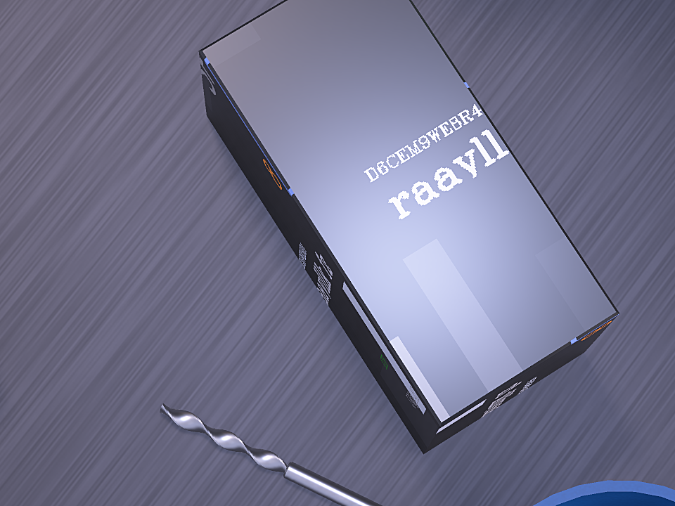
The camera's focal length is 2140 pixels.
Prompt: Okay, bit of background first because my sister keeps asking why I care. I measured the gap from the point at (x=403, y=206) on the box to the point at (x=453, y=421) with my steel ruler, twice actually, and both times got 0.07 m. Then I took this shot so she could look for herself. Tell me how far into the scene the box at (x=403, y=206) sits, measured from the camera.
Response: 0.678 m

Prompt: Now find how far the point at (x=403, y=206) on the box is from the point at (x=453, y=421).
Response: 0.07 m

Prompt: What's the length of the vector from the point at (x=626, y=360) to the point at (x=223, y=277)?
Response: 0.145 m

